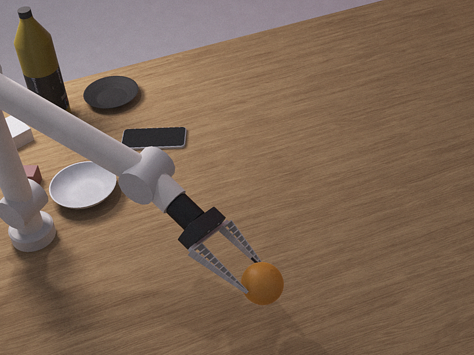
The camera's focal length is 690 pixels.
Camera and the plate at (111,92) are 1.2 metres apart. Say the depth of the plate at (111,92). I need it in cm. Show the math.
Distance from the camera = 120.0 cm (your figure)
So the depth is 120.0 cm.
